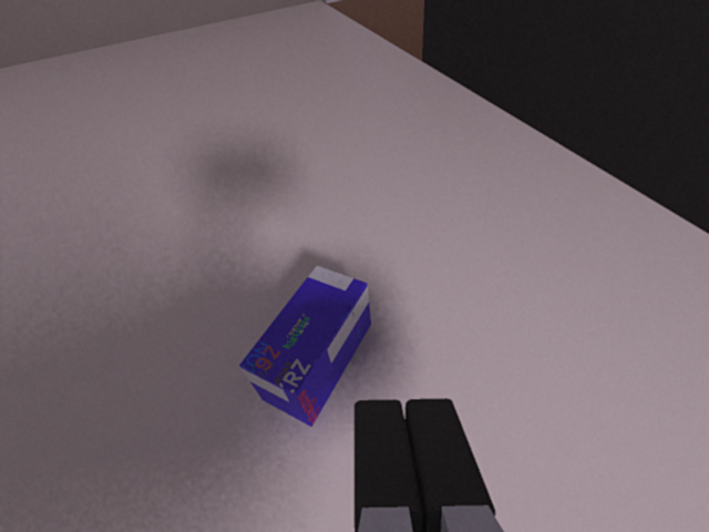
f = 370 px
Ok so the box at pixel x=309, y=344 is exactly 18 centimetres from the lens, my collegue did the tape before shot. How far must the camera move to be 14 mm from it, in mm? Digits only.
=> 166
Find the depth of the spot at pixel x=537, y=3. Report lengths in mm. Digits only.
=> 618
